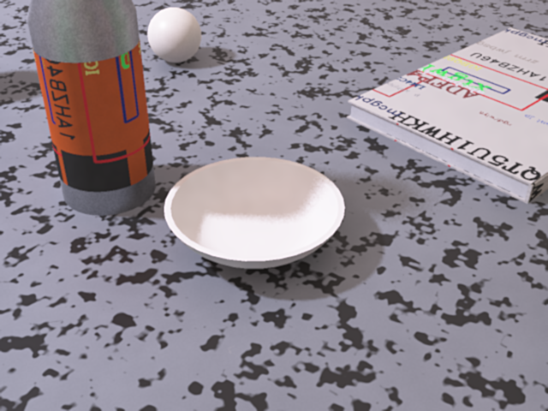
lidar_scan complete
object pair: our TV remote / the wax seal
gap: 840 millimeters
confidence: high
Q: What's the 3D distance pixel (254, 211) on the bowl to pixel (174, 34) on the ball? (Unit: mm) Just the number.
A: 196
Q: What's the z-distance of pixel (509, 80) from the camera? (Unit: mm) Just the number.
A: 475
